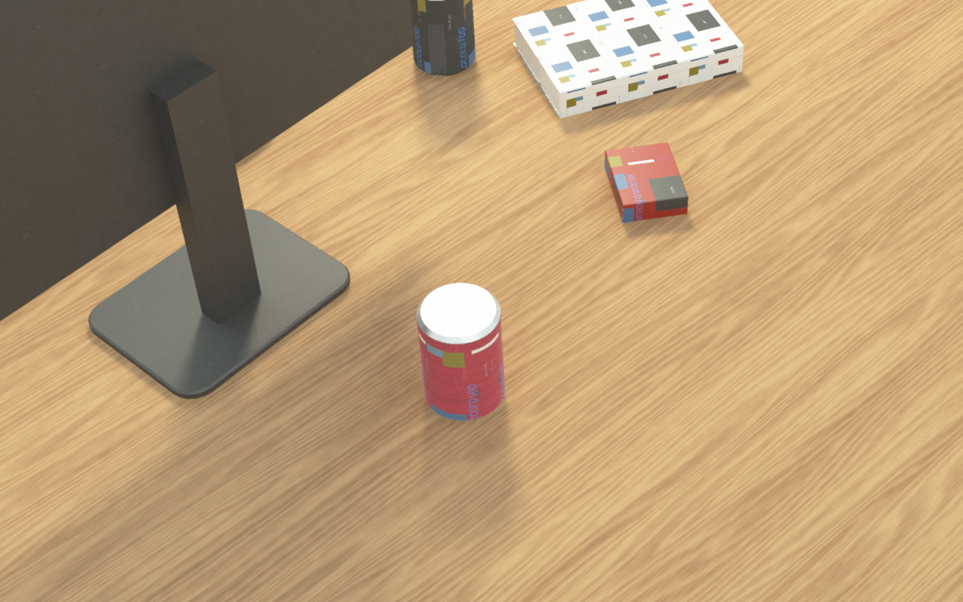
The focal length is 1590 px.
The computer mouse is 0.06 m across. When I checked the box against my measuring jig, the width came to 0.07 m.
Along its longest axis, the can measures 0.12 m.
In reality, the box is 0.07 m wide.
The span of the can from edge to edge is 0.07 m.
